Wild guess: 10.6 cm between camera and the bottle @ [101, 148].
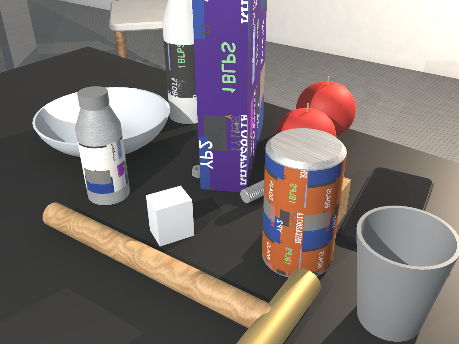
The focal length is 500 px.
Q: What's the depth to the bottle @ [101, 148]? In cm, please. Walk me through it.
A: Physical size ≈ 4.5 cm
Opposite edges: (78, 149), (123, 141)
Size in the image = √((123 − 78)² + (149 − 141)²) = 46 px
Depth = focal length × physical size / size in the image = 500 × 4.5 / 46 = 48.9 cm
